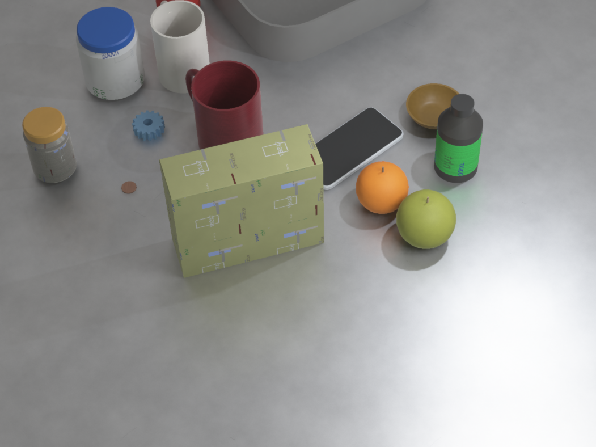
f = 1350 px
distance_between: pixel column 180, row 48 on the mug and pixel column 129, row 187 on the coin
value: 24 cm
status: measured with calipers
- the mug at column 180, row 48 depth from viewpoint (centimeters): 216
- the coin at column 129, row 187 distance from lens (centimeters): 212
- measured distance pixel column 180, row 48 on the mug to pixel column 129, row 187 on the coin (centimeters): 24
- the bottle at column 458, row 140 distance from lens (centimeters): 203
